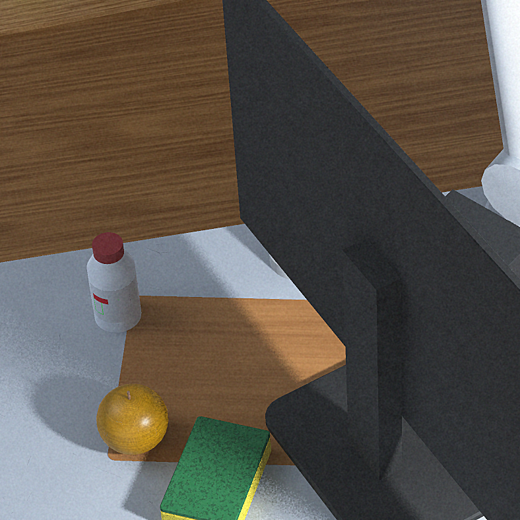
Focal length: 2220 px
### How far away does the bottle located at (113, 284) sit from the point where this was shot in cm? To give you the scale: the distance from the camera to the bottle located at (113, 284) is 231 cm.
That's 231 cm.

